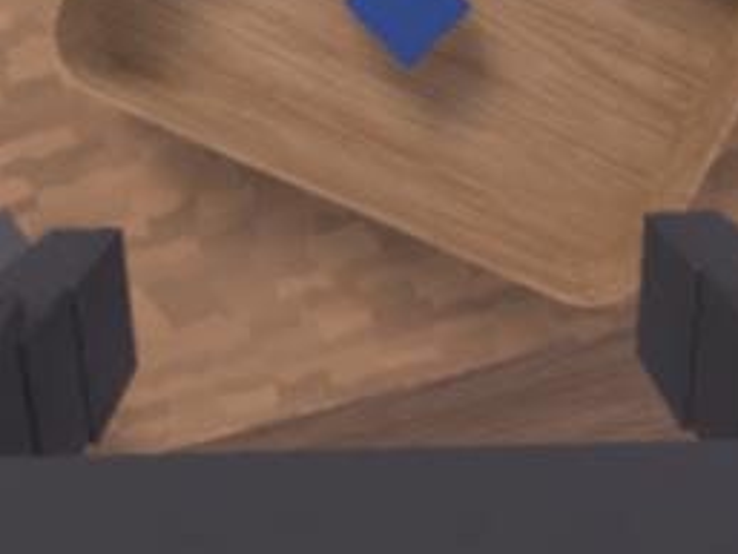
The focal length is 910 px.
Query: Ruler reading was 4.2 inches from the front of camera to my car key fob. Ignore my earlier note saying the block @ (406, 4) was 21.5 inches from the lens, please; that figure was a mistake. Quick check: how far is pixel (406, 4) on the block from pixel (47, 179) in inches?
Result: 7.7
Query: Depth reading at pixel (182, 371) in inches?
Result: 18.5
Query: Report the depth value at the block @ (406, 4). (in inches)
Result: 14.4
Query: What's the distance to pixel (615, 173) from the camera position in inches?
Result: 16.5
